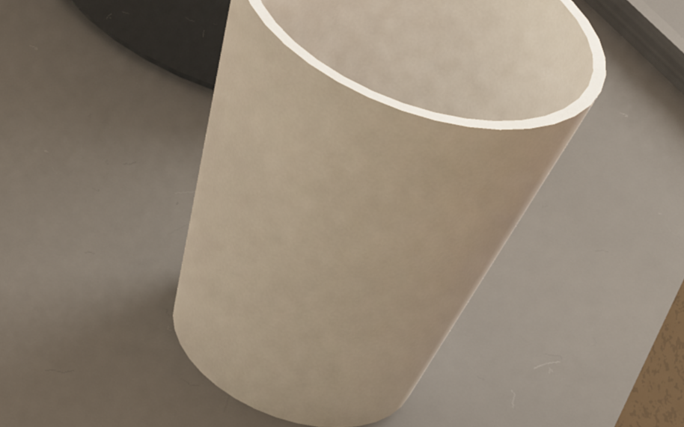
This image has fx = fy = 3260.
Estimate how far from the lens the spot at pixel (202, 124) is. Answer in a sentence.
The camera is separated from the spot at pixel (202, 124) by 85.3 cm.
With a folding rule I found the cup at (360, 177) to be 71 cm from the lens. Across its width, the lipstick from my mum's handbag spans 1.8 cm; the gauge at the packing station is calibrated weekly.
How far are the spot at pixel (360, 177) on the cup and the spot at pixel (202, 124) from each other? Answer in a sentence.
The direct distance between the spot at pixel (360, 177) on the cup and the spot at pixel (202, 124) works out to 14.6 cm.
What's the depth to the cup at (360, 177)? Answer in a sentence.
The z-distance from the camera to the cup at (360, 177) is 71 cm.
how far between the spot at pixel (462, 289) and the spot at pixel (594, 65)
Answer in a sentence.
As the crow flies, the spot at pixel (462, 289) to the spot at pixel (594, 65) is 6 cm.
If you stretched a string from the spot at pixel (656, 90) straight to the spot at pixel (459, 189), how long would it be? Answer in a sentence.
The 3D distance between the spot at pixel (656, 90) and the spot at pixel (459, 189) comes to 23.6 cm.
